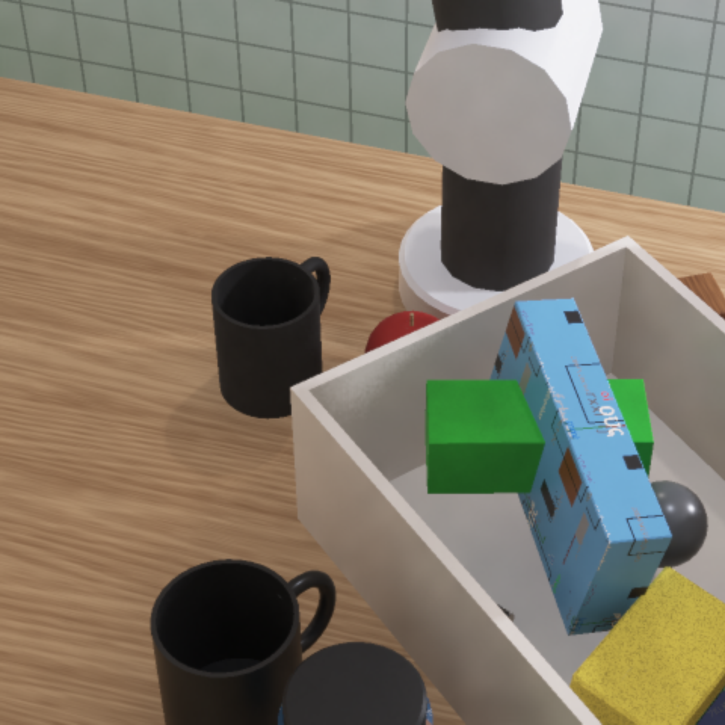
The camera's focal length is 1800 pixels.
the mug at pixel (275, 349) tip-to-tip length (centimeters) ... 10.9
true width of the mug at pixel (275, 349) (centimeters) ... 7
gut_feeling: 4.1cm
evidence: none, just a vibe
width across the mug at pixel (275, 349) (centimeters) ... 7
